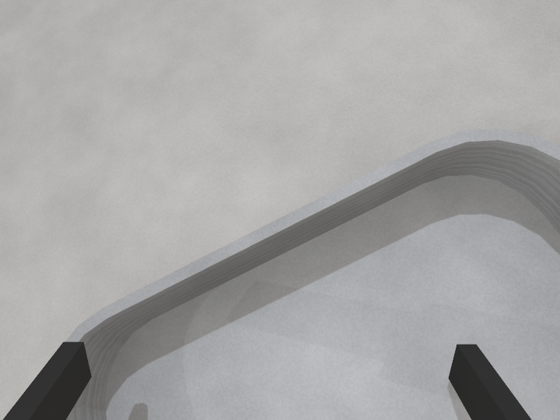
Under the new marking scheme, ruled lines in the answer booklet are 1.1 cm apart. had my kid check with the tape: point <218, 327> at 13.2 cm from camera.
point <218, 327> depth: 13.2 cm.
